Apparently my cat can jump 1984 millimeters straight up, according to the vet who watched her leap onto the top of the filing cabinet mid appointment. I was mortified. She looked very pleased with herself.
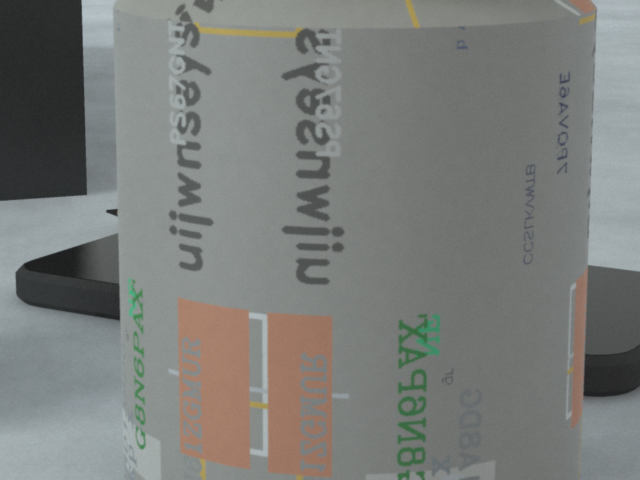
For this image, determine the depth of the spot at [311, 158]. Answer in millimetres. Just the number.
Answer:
239
